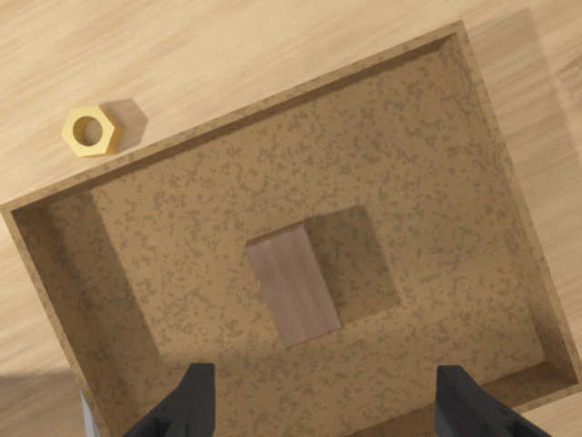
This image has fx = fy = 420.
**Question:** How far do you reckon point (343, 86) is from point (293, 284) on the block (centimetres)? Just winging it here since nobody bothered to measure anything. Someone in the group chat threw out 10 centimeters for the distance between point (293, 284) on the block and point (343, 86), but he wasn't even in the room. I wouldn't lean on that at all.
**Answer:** 11.2

